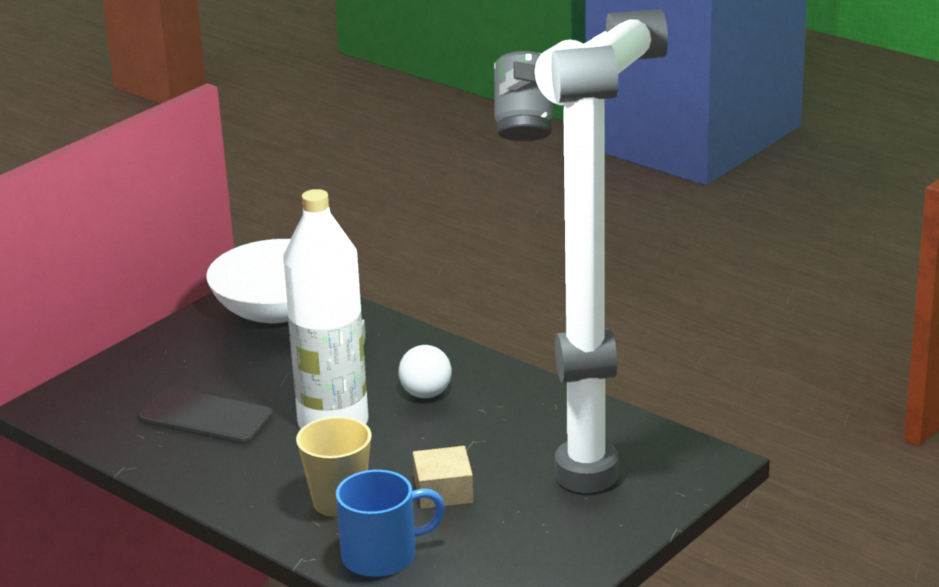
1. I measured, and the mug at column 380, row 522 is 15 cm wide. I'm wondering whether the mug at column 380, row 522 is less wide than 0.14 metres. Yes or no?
No
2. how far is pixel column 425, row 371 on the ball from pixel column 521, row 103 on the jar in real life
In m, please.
0.44
